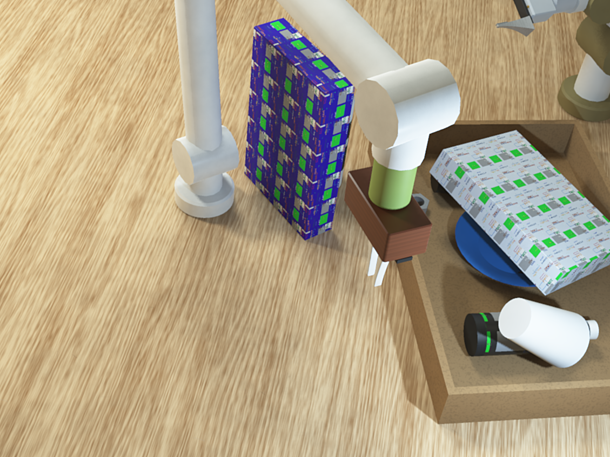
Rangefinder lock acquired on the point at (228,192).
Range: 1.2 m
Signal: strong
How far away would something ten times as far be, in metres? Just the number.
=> 12
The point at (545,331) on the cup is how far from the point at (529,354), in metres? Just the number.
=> 0.12
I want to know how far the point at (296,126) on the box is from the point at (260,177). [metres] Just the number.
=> 0.15
